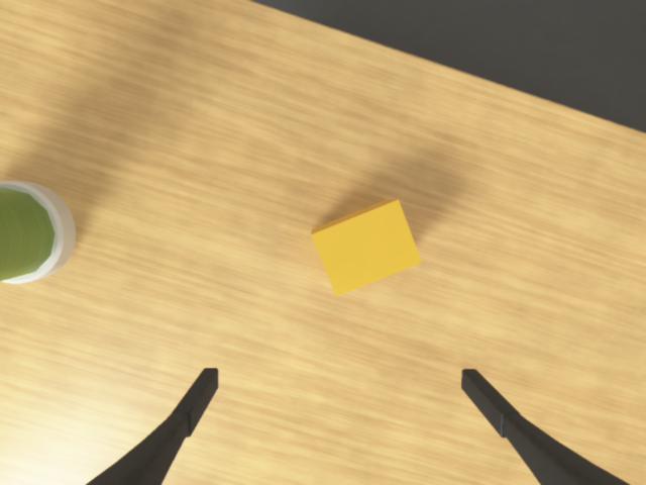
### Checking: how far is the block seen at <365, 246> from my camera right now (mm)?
306 mm

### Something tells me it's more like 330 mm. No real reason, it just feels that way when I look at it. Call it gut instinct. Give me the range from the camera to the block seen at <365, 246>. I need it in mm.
306 mm

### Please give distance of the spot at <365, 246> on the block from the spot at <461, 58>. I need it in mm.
976 mm

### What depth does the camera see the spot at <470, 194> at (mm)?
356 mm

